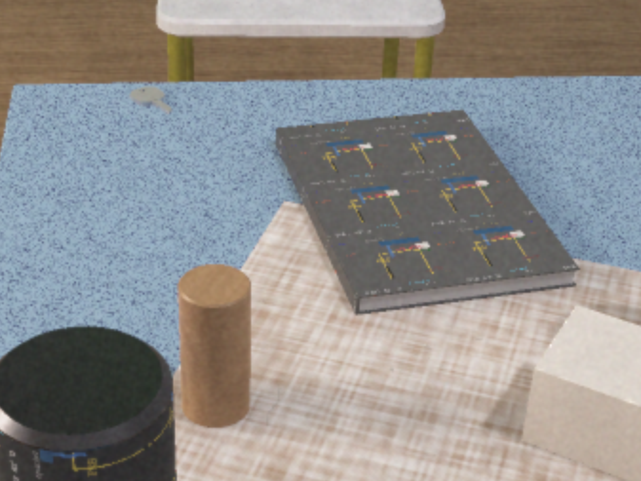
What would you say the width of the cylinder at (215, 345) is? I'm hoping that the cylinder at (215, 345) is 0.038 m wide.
0.034 m
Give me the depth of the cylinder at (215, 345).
0.616 m
